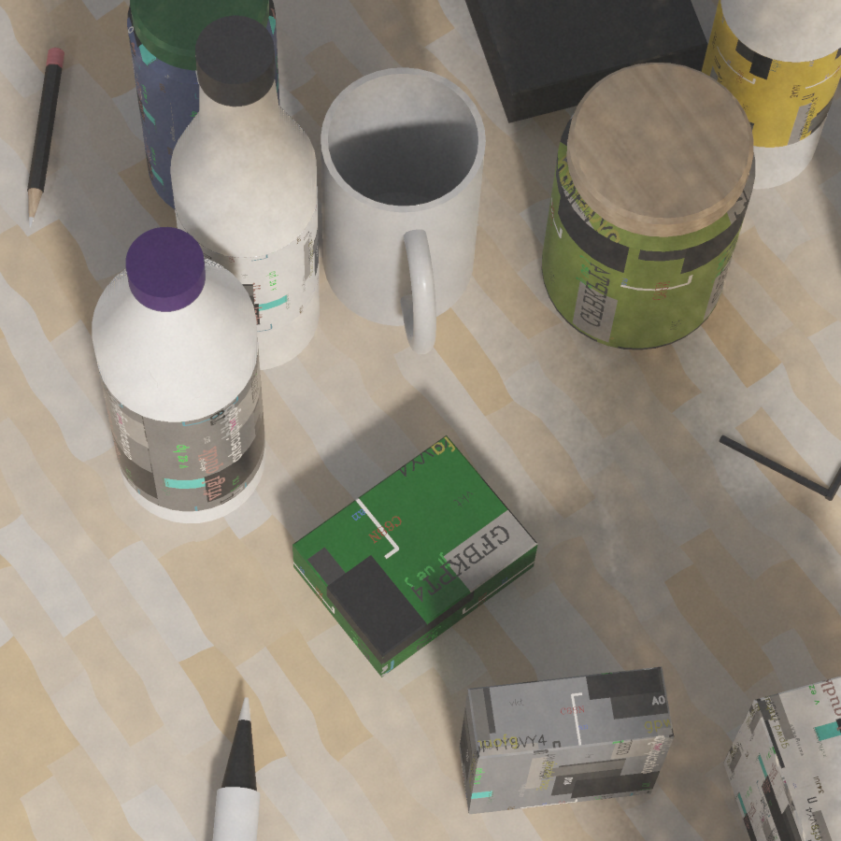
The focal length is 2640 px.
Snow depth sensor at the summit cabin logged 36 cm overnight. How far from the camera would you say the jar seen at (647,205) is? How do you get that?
Real size ≈ 8.1 cm
Edge pixels: (552, 187), (741, 225)
Size in the image = √((741 − 552)² + (225 − 187)²) = 193 px
Depth = focal length × real size / size in the image = 2640 × 8.1 / 193 = 110.8 cm
